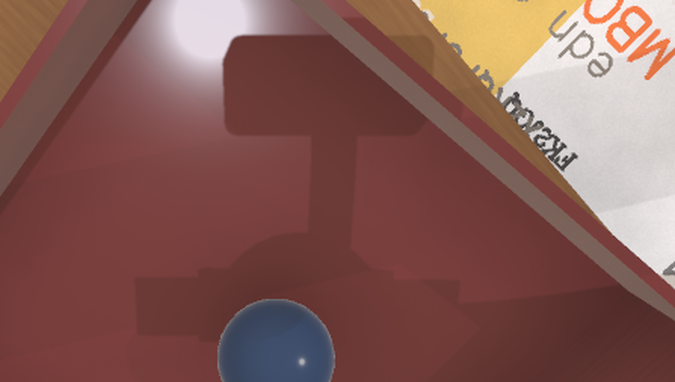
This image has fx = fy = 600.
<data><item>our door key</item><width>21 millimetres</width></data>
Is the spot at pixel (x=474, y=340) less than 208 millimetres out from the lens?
no
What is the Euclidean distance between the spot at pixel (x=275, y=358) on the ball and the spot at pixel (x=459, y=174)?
96 millimetres
